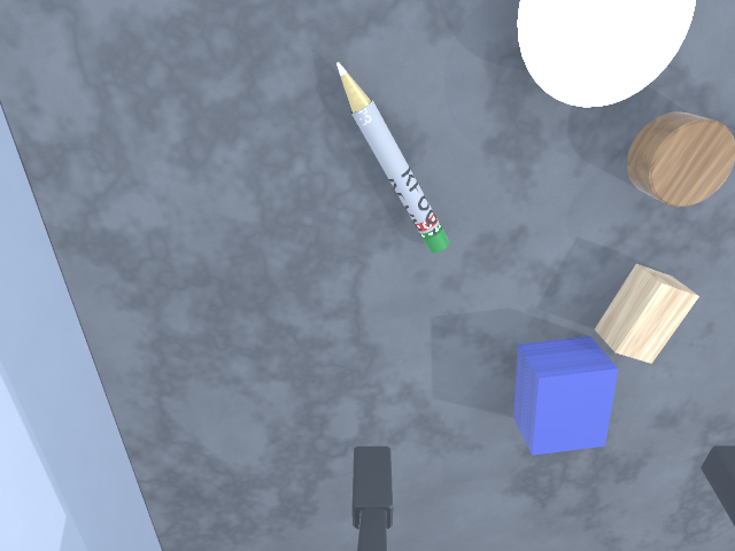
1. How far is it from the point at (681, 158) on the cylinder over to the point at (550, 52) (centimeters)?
~10 cm
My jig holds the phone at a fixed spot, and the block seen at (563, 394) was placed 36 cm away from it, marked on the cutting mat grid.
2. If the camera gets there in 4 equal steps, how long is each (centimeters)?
9 cm
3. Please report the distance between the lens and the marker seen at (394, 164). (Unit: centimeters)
~31 cm
